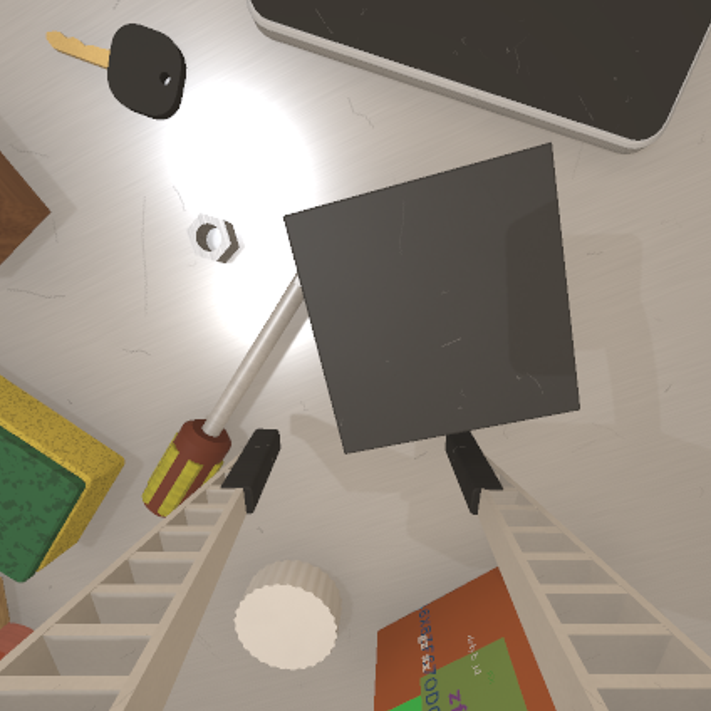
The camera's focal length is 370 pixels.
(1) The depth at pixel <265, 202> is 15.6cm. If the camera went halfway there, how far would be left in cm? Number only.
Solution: 7.8
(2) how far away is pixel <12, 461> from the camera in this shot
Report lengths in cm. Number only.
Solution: 15.1
